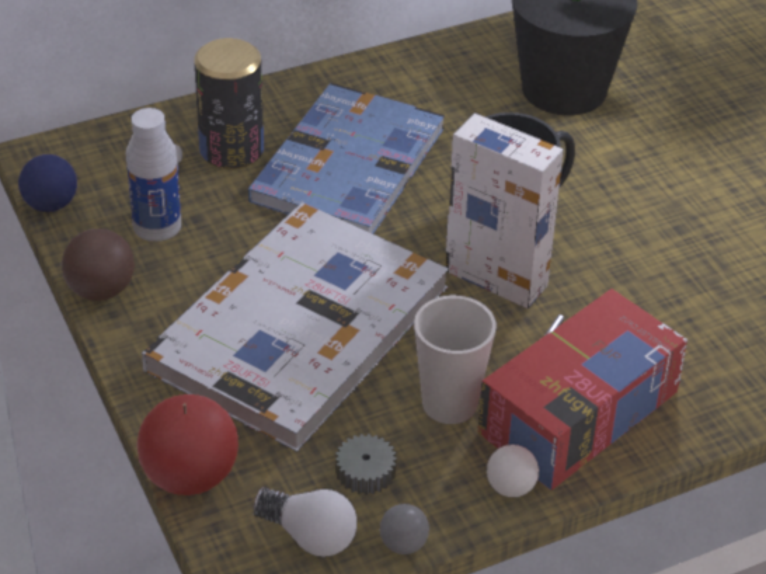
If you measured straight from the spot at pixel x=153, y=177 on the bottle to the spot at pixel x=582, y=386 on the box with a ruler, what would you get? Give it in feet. 1.5 ft or so.
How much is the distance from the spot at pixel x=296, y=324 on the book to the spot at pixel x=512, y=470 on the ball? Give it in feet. Roughly 0.8 ft.
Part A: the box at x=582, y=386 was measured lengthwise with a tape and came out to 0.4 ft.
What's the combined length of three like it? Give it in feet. That comes to 1.2 ft.
